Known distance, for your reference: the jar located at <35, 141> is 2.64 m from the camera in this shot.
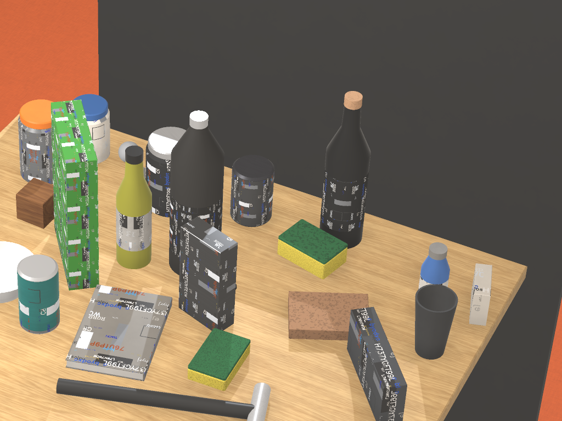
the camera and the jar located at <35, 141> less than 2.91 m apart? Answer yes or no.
yes
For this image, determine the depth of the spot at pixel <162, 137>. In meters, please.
2.61 m
